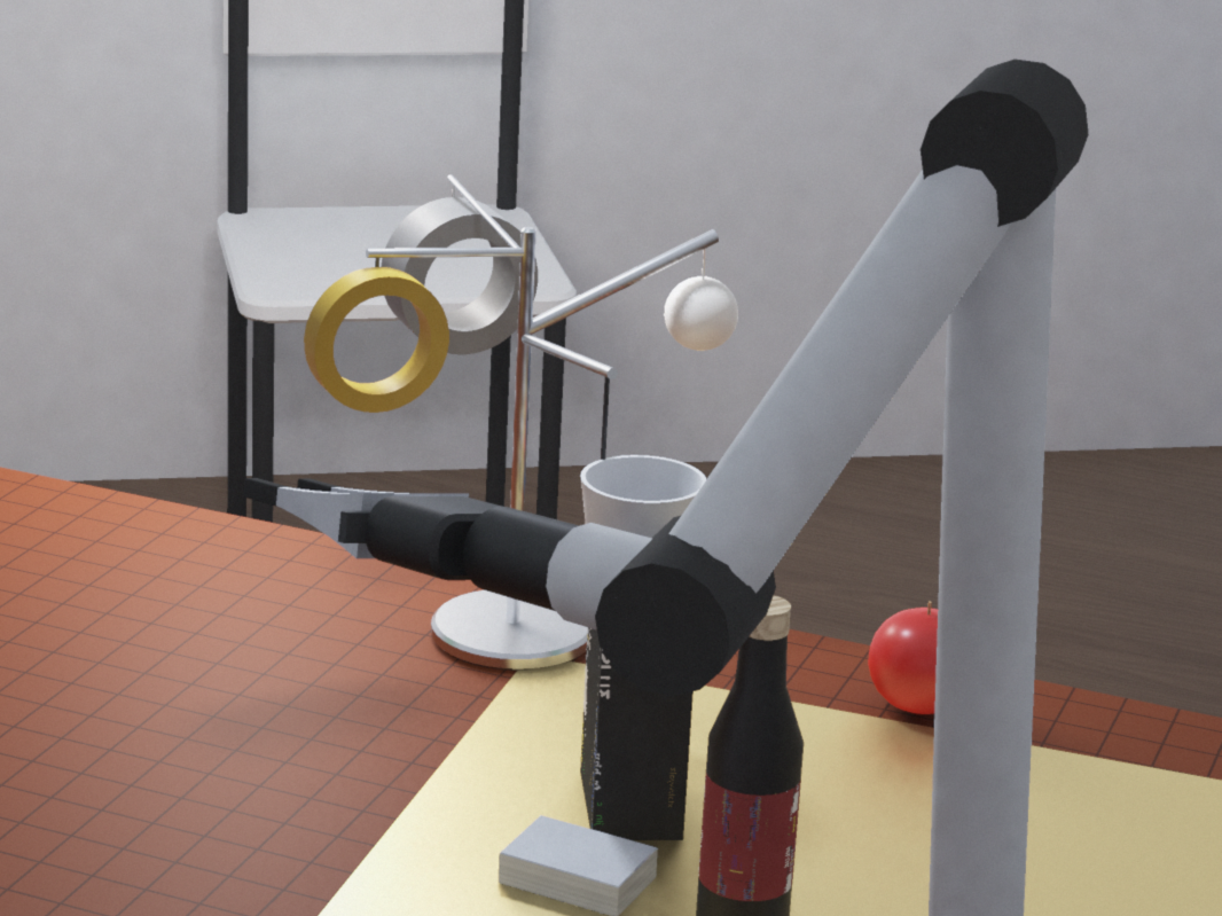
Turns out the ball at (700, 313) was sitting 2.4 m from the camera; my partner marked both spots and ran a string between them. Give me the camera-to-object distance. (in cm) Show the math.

Distance from the camera ≈ 240.0 cm (as stated)
So the depth is 240.0 cm.
